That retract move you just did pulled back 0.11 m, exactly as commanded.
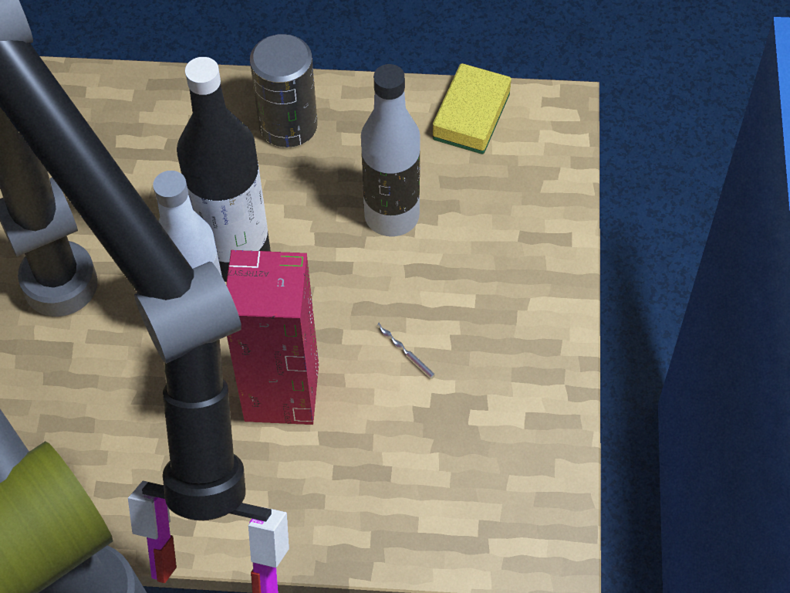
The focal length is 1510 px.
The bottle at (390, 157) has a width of 0.06 m.
